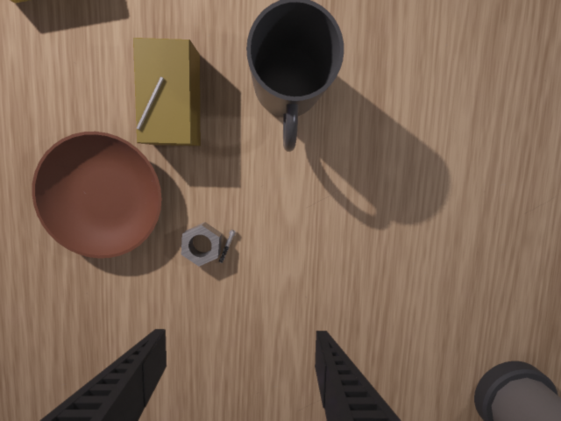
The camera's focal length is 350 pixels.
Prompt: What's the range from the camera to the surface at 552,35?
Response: 367 millimetres

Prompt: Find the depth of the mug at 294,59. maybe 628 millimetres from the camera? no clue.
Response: 360 millimetres

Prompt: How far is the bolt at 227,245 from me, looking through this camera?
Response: 384 millimetres

